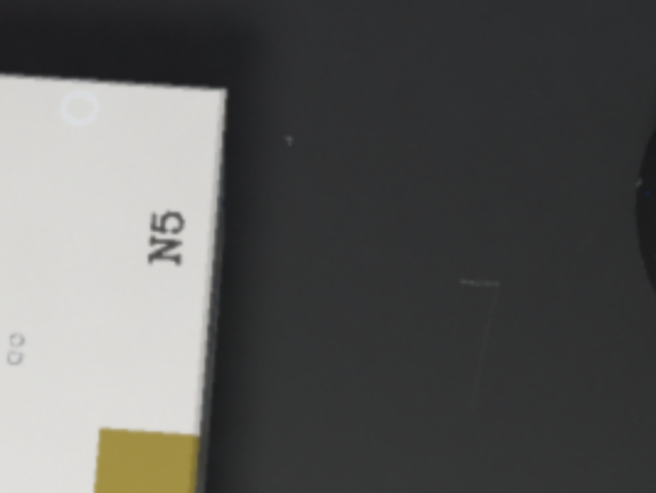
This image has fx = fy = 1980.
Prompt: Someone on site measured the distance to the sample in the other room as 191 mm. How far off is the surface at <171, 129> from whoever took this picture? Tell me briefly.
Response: Around 282 mm.

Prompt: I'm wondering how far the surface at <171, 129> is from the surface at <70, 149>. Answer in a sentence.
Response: They're about 15 mm apart.

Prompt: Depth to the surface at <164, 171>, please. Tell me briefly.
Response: About 280 mm.

